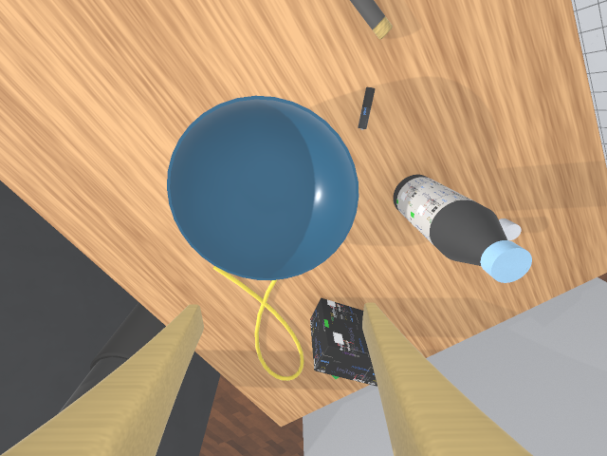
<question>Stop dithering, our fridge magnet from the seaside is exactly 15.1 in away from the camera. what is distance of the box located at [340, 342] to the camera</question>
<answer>About 14.2 in.</answer>
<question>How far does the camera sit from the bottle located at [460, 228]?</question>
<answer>Estimated at 9.5 in.</answer>
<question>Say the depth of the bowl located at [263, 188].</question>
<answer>14.2 in from the camera.</answer>
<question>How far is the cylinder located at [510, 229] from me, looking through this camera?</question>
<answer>The camera is 14.9 in from the cylinder located at [510, 229].</answer>
